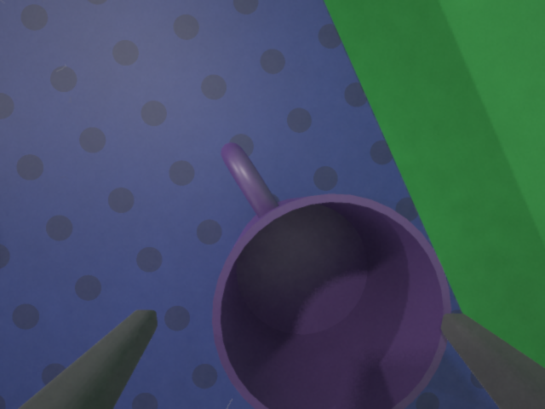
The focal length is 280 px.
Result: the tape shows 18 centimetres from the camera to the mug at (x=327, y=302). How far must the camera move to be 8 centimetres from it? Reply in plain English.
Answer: That comes to 10 centimetres.
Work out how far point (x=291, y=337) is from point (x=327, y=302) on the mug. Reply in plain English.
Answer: It comes to 3.1 centimetres.
